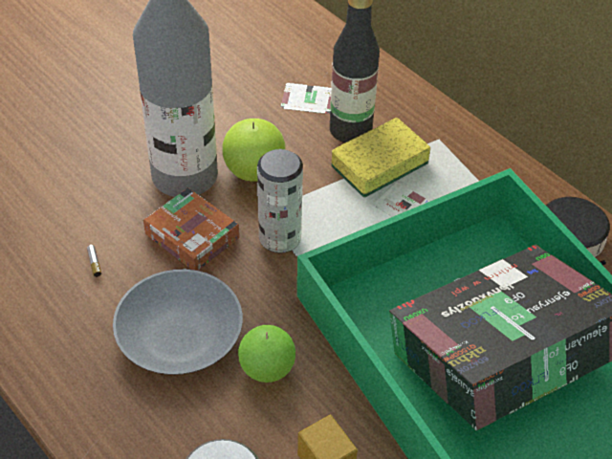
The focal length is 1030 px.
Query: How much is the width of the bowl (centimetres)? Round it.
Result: 15 centimeters
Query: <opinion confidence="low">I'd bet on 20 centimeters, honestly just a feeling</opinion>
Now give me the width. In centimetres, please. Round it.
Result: 15 centimeters
